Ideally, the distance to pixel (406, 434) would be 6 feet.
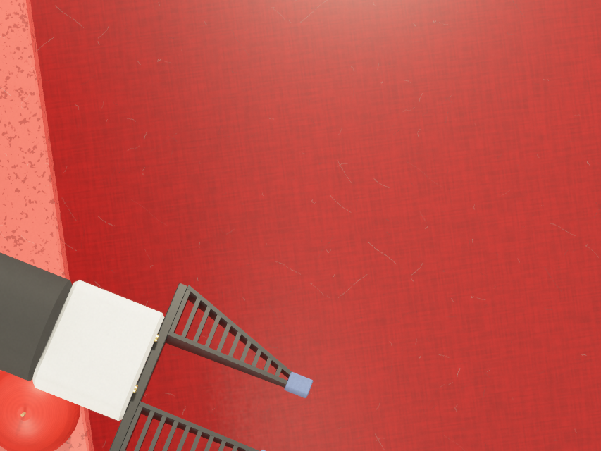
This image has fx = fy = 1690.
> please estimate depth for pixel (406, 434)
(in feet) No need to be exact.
about 7 feet
